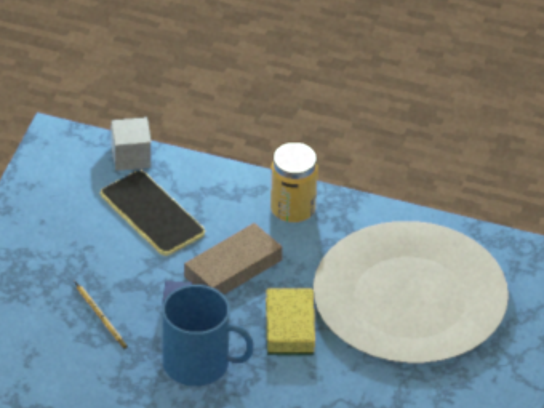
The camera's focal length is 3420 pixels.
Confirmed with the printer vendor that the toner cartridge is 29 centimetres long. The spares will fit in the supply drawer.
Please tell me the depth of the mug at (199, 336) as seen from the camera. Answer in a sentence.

It's about 450 centimetres away.

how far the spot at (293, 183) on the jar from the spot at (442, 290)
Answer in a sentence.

My estimate is 25 centimetres.

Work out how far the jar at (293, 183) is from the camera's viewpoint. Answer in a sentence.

I'd estimate 472 centimetres.

